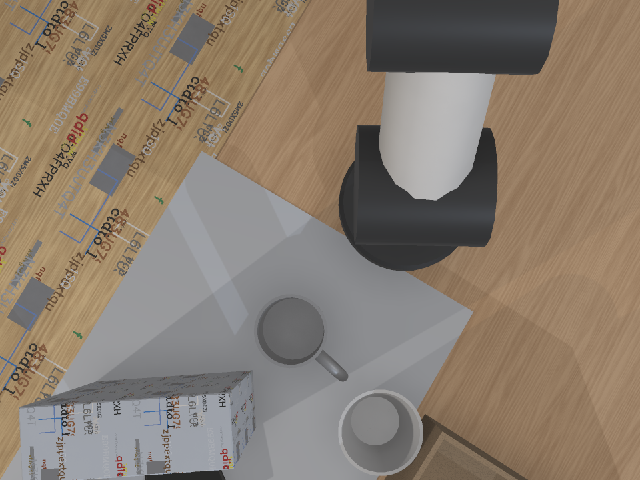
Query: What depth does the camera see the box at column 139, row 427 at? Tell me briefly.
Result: 63.1 cm.
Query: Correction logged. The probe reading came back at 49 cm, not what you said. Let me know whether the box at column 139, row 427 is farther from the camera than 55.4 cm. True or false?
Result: False
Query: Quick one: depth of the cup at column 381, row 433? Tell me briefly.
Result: 65.6 cm.
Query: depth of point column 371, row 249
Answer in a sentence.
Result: The depth is 64.3 cm.
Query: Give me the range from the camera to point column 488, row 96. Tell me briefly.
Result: 46.3 cm from the camera.
